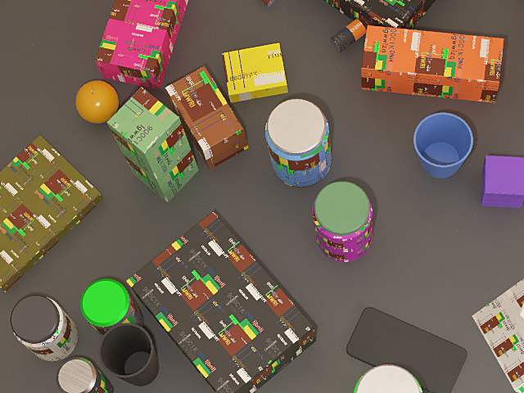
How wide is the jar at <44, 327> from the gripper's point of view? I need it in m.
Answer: 0.07 m.
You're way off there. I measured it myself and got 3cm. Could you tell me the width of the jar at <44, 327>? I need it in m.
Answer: 0.03 m.
